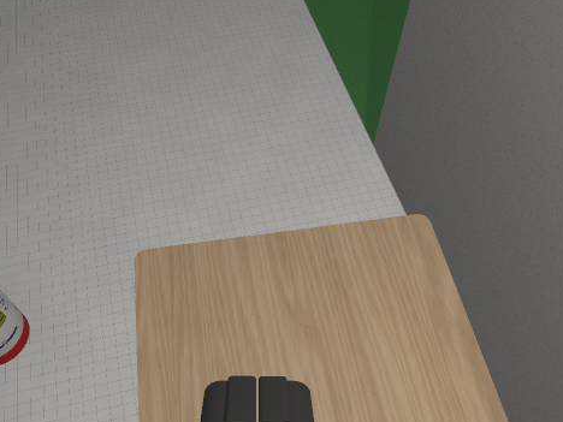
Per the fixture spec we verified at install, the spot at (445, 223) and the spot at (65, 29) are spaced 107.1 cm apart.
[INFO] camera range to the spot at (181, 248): 67.7 cm
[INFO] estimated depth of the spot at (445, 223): 150.3 cm
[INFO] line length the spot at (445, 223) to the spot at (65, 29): 107.1 cm
